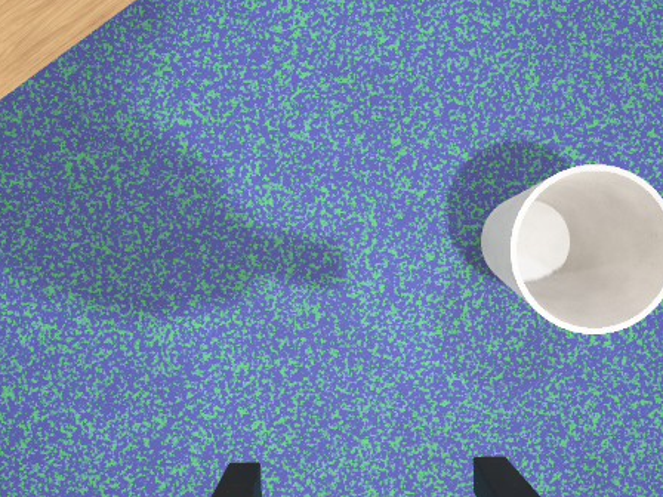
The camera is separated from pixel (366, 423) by 359 mm.
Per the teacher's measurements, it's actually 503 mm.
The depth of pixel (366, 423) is 503 mm.
